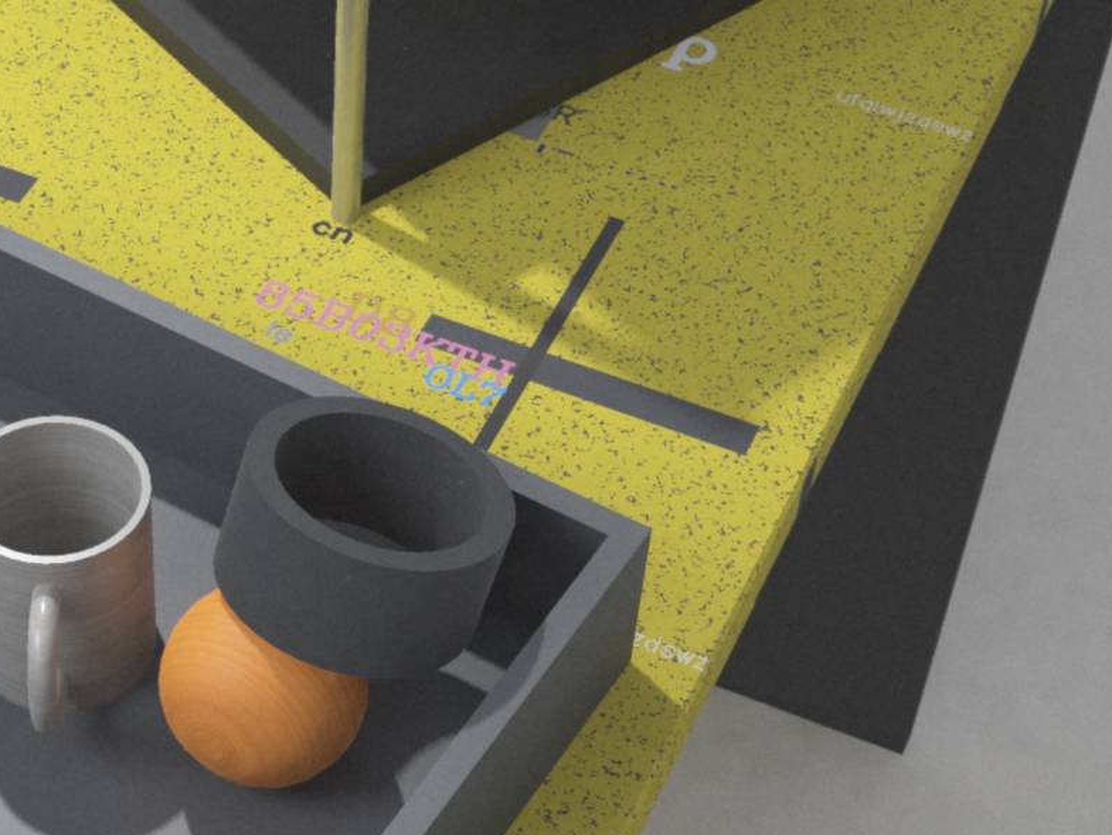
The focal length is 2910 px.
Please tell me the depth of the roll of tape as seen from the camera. 95.7cm
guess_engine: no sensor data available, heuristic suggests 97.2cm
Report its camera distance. 95.7cm
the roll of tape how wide 9.2cm
